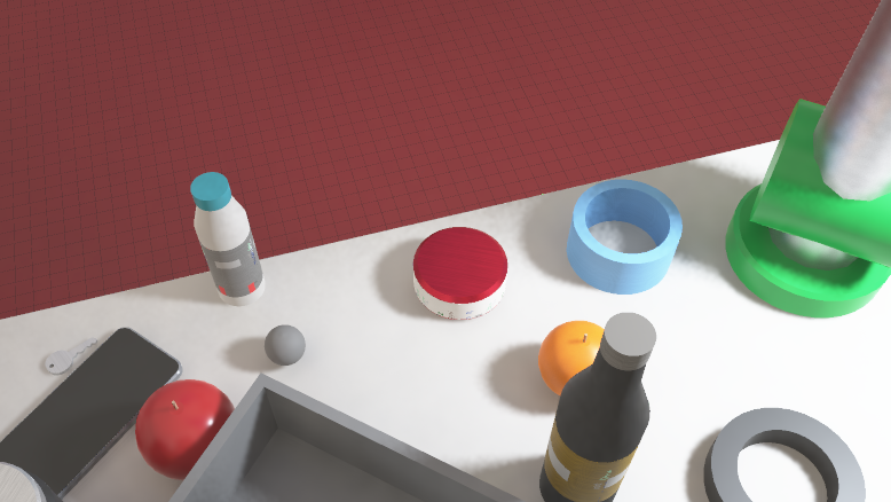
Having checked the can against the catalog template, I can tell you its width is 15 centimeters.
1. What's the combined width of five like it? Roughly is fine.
That would be 75 centimeters.
